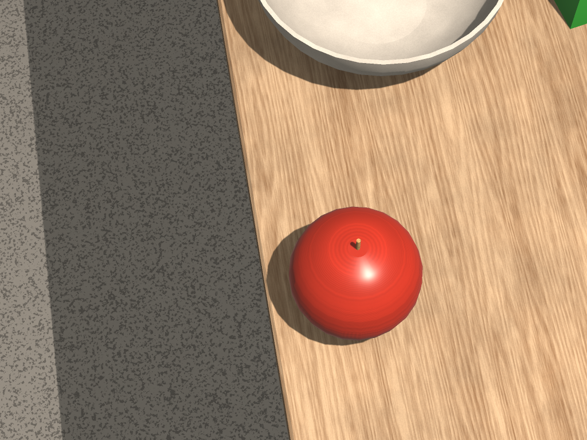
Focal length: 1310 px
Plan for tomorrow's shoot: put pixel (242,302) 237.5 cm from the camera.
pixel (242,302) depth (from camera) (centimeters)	180.3
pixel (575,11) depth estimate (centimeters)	87.5
